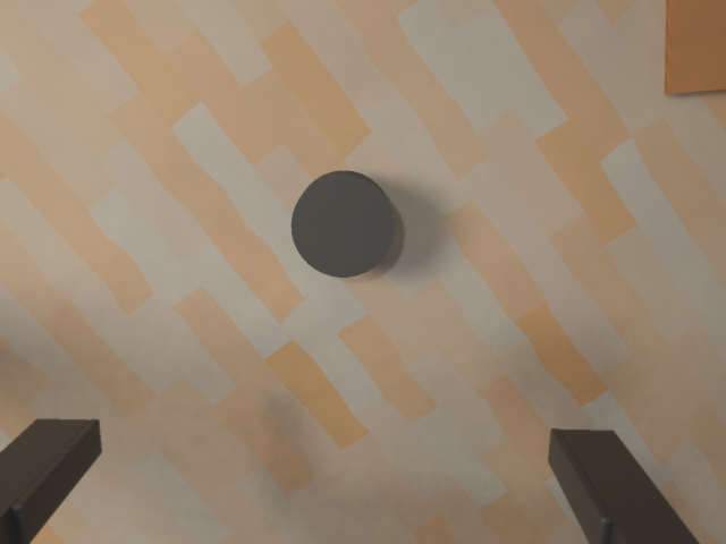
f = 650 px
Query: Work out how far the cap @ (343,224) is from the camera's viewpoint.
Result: 286 mm
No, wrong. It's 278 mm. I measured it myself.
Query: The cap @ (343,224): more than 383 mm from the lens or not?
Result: No
